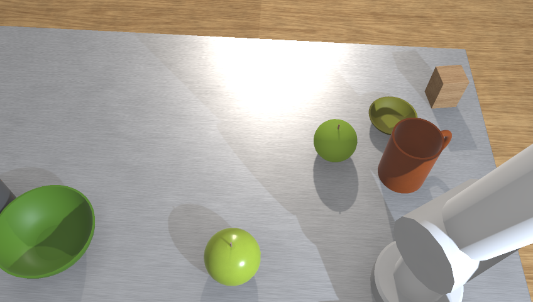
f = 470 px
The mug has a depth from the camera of 74 cm.
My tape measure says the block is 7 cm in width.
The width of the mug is 7 cm.
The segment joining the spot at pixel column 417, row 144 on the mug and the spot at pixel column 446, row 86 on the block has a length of 13 cm.
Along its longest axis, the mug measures 12 cm.
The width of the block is 7 cm.
